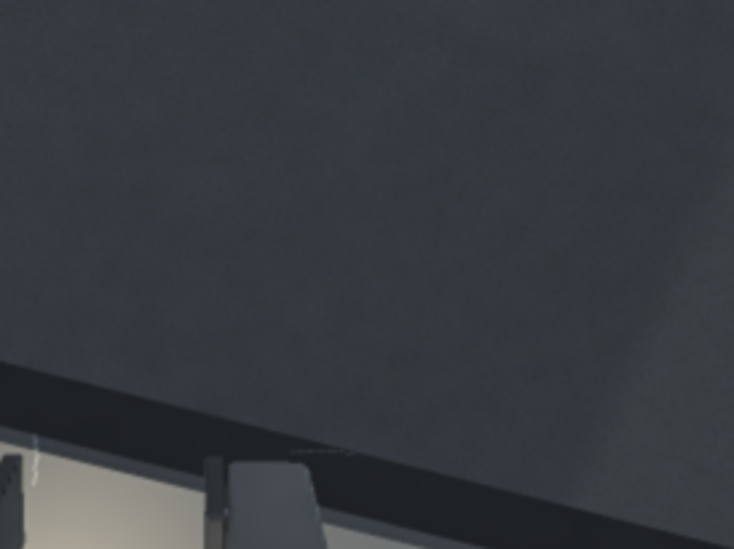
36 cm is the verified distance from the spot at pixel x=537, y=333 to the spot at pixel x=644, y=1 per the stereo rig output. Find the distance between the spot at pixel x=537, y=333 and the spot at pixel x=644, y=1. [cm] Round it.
36
